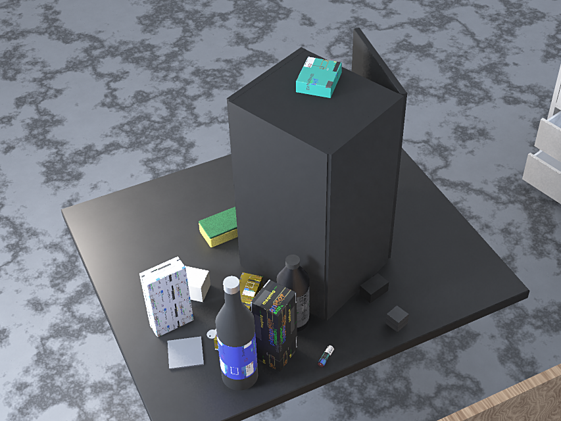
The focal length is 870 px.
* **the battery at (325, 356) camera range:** 1.8 metres
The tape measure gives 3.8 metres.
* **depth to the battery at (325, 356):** 3.8 metres
